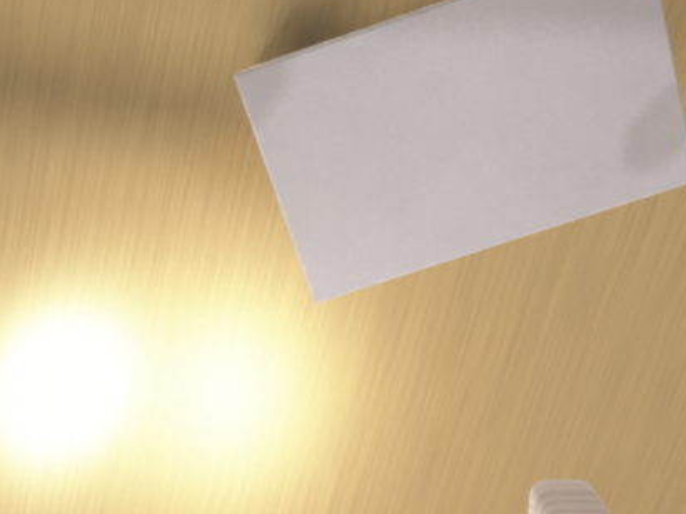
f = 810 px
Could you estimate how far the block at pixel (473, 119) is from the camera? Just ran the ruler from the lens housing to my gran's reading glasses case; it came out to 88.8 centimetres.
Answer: 18.2 centimetres
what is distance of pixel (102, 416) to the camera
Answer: 26.2 centimetres
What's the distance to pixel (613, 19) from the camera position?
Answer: 17.7 centimetres
